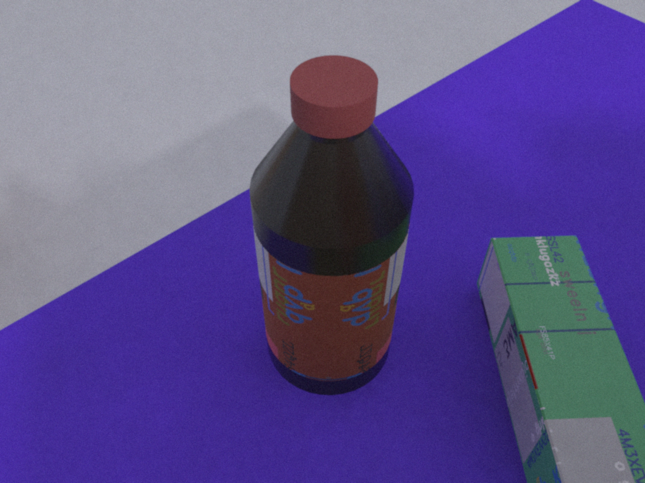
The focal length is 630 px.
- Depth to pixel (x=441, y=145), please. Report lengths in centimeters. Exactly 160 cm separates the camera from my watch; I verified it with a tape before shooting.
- The depth is 44 cm.
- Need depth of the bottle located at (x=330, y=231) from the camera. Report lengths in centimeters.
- 22.6 cm from the camera.
